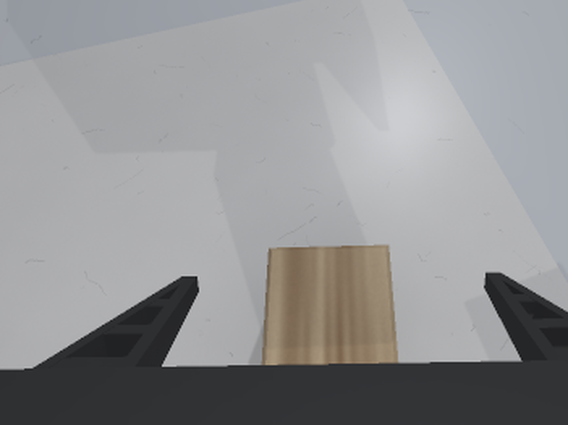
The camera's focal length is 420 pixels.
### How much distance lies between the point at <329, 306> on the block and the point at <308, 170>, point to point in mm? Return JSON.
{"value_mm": 65}

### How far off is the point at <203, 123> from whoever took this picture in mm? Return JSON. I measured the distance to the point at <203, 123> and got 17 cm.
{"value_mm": 170}

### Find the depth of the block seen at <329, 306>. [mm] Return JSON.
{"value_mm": 106}

